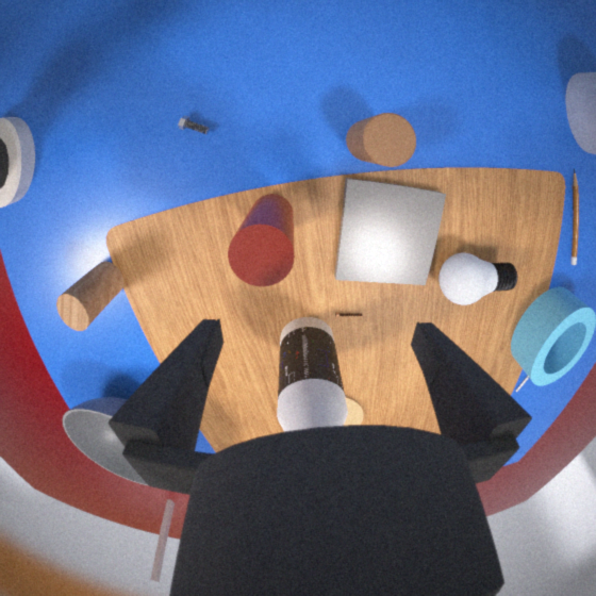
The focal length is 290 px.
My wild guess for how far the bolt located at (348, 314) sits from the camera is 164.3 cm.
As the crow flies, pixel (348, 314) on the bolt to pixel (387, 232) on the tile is 8.1 cm.
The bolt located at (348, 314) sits 25.2 cm from the camera.
